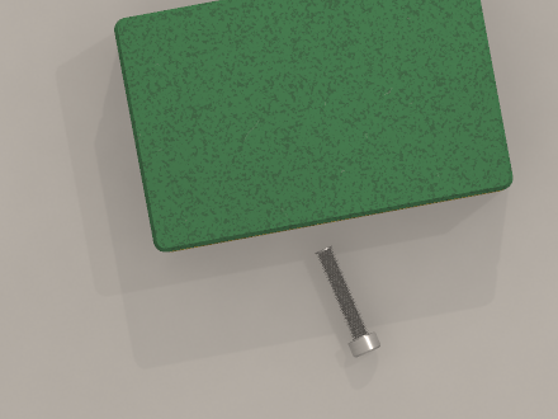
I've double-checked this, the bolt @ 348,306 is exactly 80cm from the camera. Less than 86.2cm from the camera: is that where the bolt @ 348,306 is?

Yes

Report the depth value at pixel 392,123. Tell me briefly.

The camera is 78.4cm from pixel 392,123.

